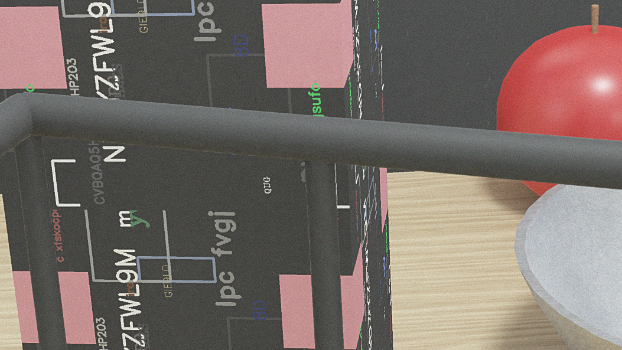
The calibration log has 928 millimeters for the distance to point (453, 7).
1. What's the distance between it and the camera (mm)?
928
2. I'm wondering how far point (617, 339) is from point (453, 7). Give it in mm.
519
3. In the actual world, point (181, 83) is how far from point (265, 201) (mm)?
29
